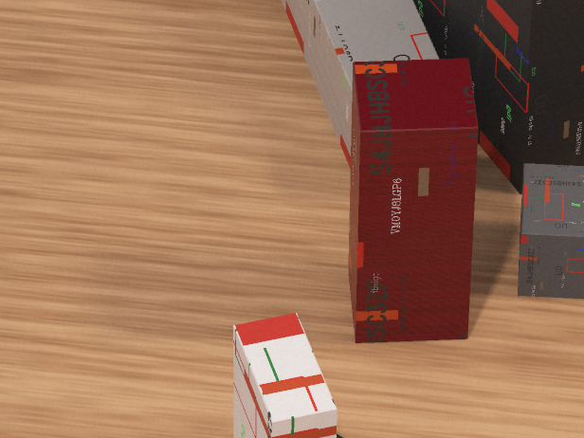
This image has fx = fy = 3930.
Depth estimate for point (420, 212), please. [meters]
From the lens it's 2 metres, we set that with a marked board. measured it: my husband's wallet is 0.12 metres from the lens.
2
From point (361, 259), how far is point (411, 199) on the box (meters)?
0.05
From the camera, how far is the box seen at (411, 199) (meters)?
1.99
